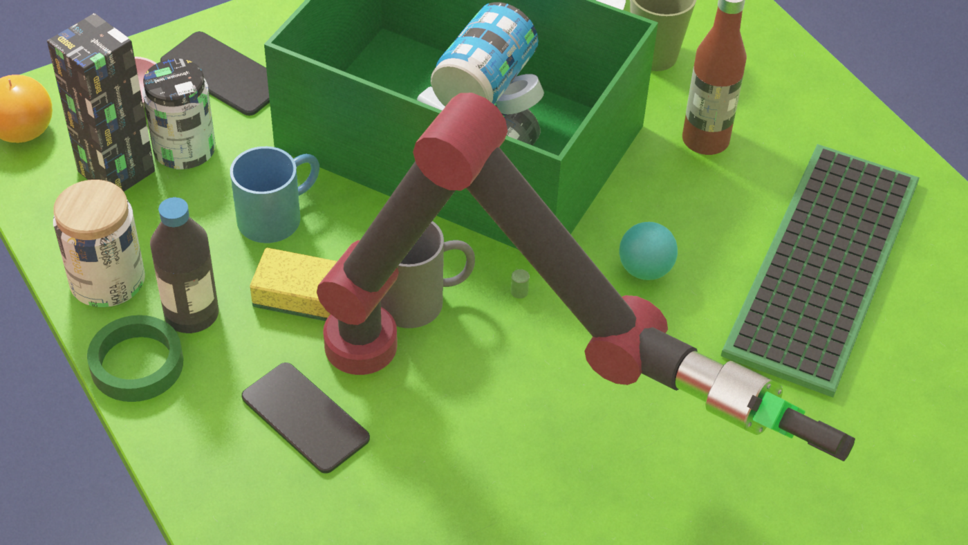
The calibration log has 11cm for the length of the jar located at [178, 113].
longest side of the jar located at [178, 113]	11cm.
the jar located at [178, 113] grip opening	6cm.
